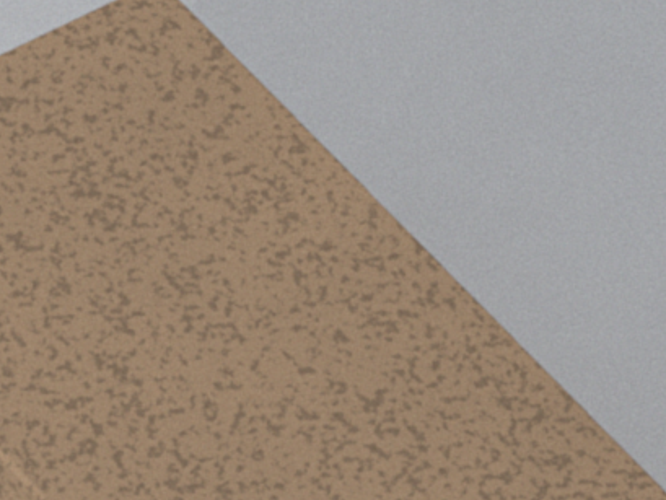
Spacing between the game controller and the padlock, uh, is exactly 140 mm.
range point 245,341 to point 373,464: 31 mm
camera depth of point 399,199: 749 mm
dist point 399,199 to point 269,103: 85 mm
